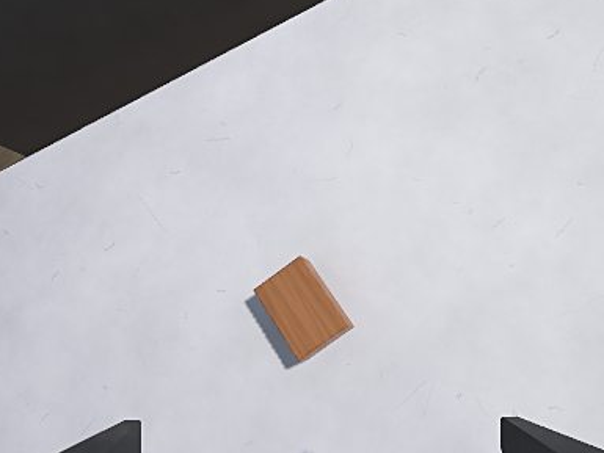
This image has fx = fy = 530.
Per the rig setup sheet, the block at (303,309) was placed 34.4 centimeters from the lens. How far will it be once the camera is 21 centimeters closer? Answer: Going by the figure you gave, it's 13.4 centimeters.
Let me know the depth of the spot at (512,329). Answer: The distance between the lens and the spot at (512,329) is 33.9 centimeters.
